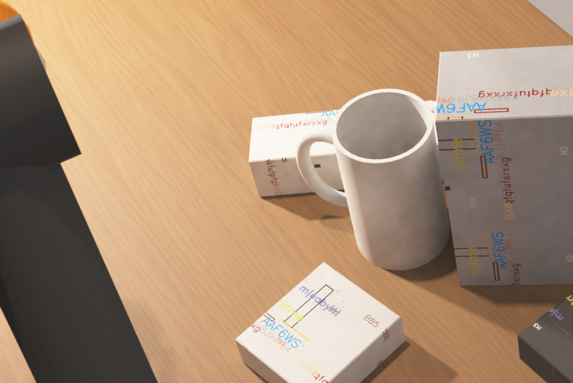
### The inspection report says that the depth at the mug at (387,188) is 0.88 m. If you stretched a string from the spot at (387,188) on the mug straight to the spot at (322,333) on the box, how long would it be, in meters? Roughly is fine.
0.1 m

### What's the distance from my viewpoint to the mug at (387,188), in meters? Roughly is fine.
0.88 m

